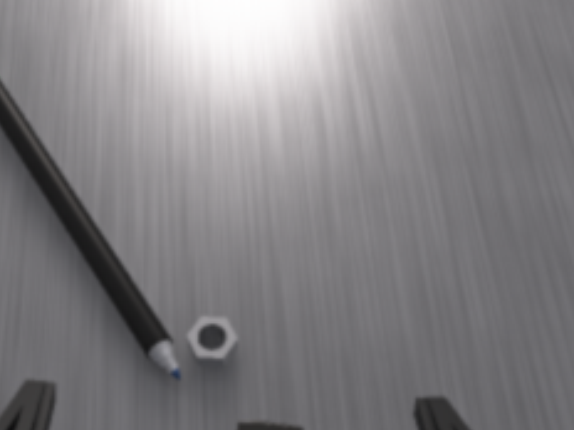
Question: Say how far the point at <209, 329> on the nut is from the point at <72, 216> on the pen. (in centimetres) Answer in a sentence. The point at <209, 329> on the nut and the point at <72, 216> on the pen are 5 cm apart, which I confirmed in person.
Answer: It comes to 5 cm.

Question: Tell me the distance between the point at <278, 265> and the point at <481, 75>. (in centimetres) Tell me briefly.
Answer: Straight line: 9.2 cm.

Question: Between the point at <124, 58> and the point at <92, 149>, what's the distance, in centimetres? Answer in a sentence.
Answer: I get 3.7 cm.

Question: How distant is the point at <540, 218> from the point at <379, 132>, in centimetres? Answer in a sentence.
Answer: I get 5.2 cm.

